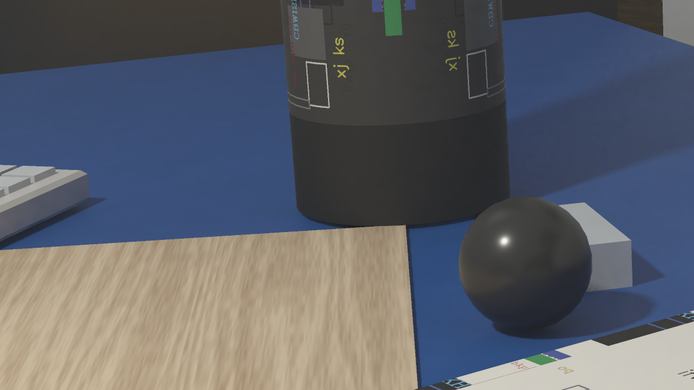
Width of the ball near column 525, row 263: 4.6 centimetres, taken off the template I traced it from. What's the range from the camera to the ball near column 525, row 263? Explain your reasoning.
Physical size ≈ 4.6 cm (as stated)
Opposite edges: (462, 282), (588, 243)
Size in pixels = √((588 - 462)² + (282 - 243)²) = 132 px
Focal length ≈ 1920 px
Depth = focal length × physical size / size in pixels = 1920 × 4.6 / 132 = 66.9 cm
